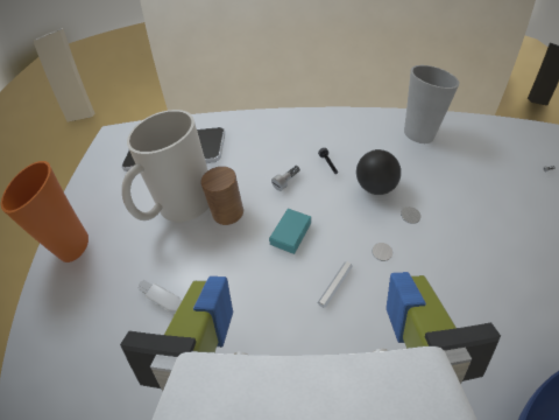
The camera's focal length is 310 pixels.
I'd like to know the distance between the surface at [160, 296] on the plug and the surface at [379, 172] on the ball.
10.5 in.
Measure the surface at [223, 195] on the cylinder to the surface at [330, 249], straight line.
4.9 in.
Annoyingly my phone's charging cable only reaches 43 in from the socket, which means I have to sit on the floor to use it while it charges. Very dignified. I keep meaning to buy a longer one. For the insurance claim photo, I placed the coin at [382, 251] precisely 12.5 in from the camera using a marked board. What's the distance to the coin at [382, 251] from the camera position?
12.5 in.
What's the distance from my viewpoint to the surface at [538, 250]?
11.7 in.
